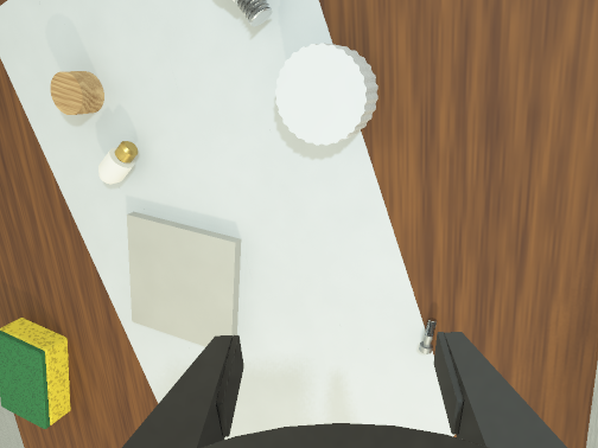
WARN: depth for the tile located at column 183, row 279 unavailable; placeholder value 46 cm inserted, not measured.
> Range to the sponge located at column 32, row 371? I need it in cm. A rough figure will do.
49
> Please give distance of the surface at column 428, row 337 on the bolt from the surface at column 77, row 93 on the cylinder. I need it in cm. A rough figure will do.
32
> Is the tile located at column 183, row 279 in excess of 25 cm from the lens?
Yes.
